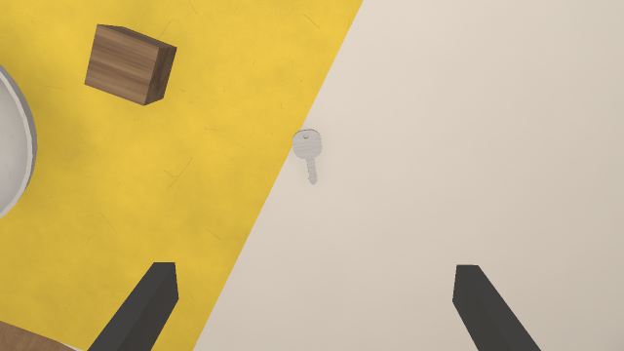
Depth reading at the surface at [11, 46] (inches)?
11.9 in
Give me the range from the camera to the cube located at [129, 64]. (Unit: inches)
10.6 in
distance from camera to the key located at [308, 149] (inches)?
12.8 in
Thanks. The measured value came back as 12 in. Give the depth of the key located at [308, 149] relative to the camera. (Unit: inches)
12 in
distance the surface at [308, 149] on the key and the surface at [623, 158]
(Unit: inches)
9.5 in
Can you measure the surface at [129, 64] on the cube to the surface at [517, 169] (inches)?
11.1 in
